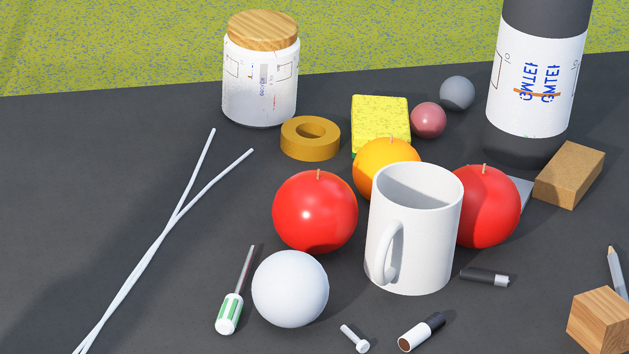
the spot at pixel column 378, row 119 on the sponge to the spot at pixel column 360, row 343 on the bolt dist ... 348 millimeters.
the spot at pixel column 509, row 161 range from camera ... 1341 millimeters.
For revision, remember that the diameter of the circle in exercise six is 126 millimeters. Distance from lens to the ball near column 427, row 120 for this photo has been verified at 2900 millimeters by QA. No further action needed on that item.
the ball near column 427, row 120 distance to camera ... 2900 millimeters.
